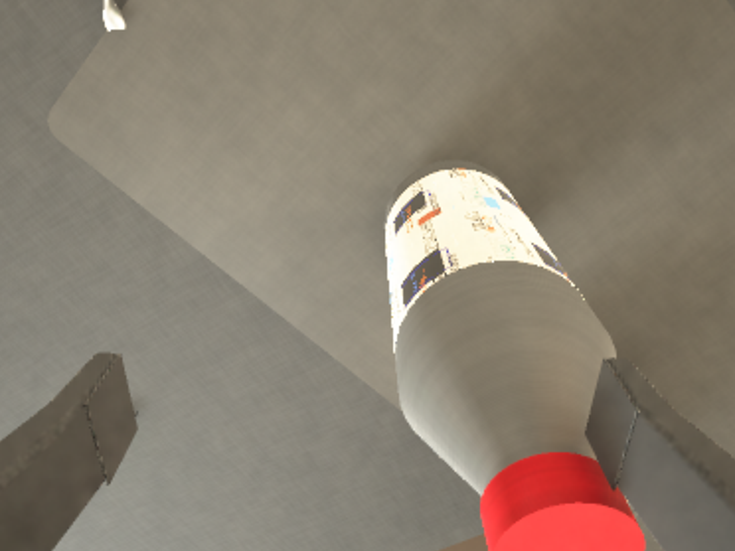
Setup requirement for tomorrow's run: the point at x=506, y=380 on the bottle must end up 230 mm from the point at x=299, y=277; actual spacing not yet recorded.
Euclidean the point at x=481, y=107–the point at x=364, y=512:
258 mm
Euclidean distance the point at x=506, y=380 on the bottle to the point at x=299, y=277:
168 mm
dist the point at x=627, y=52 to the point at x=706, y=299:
135 mm
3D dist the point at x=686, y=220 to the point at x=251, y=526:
312 mm
